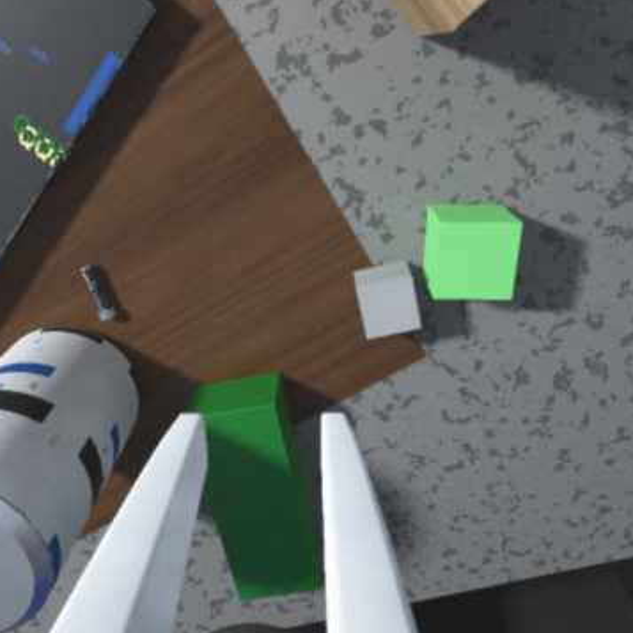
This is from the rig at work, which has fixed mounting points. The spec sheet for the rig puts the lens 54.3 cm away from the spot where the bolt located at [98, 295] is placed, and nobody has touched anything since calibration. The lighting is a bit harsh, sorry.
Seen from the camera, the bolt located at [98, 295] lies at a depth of 54.3 cm.
